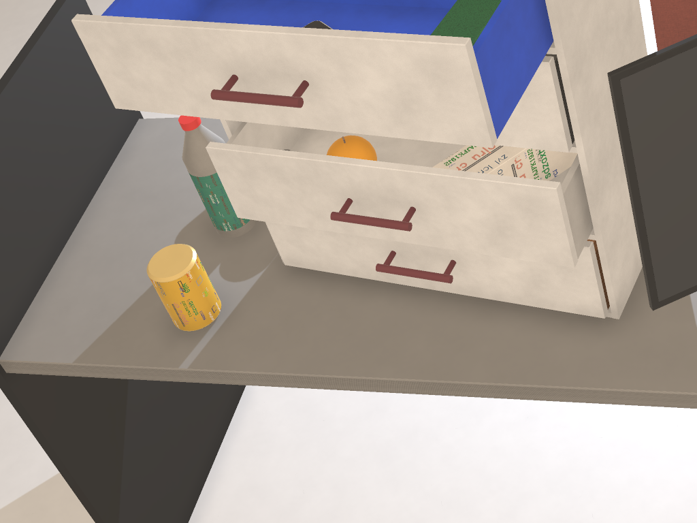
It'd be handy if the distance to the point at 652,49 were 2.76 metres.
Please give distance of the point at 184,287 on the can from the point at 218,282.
Around 0.13 metres.

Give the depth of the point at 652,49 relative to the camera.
Around 3.11 metres.

